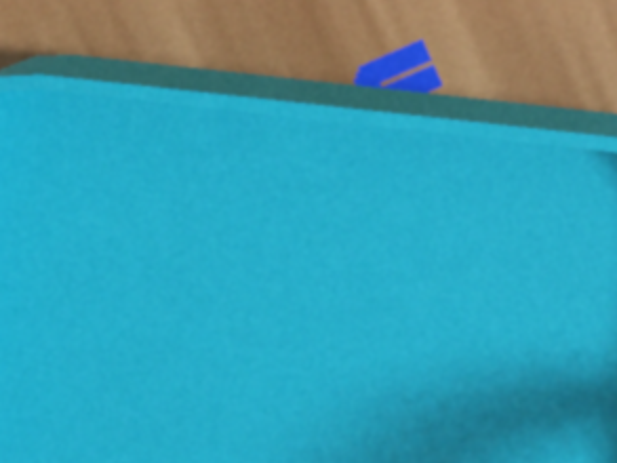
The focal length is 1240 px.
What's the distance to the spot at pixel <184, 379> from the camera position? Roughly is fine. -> It's roughly 21 cm from the lens.
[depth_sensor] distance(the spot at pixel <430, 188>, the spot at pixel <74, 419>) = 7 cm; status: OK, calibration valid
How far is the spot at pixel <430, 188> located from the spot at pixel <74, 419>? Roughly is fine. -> I get 7 cm.
